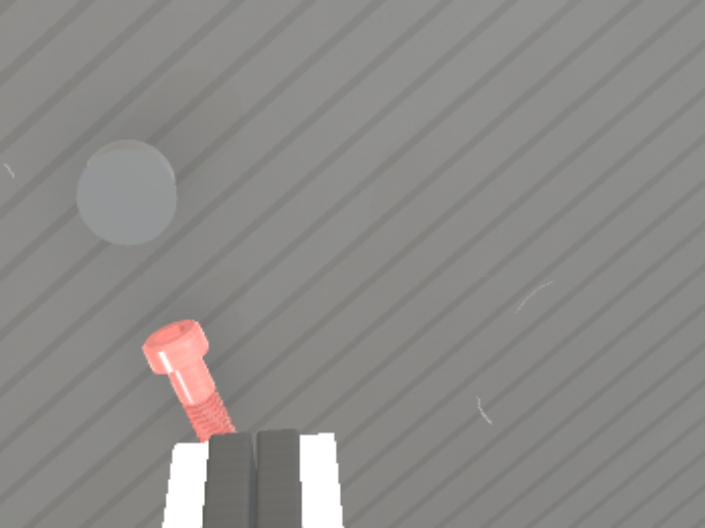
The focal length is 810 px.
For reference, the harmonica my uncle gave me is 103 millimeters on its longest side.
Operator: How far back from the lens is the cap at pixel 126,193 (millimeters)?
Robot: 145 millimeters.
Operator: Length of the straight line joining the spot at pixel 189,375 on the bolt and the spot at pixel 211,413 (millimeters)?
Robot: 10 millimeters.
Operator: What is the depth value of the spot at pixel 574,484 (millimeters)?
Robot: 202 millimeters.
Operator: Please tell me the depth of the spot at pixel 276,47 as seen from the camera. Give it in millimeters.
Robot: 157 millimeters.
